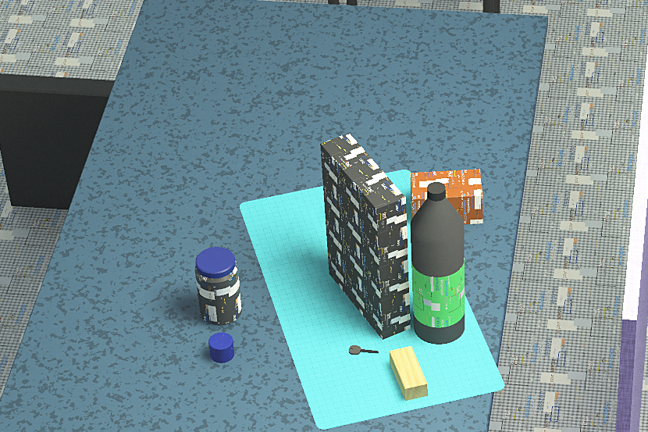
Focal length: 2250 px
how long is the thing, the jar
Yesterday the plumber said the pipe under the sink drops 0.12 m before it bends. Around 0.14 m.
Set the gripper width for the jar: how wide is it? Around 0.07 m.
